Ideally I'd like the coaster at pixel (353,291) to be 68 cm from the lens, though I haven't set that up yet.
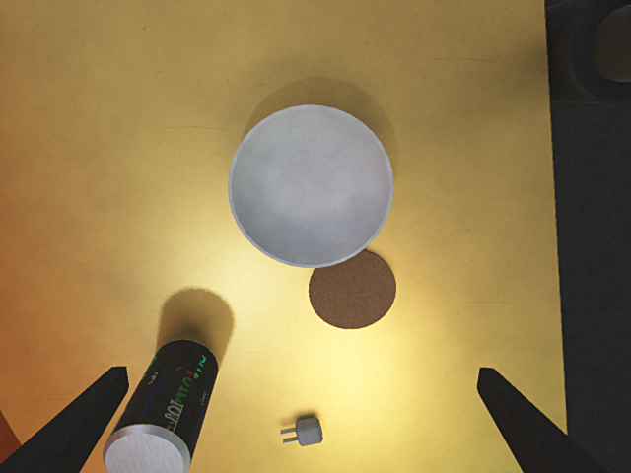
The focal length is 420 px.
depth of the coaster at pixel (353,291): 40.4 cm
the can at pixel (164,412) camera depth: 32.2 cm
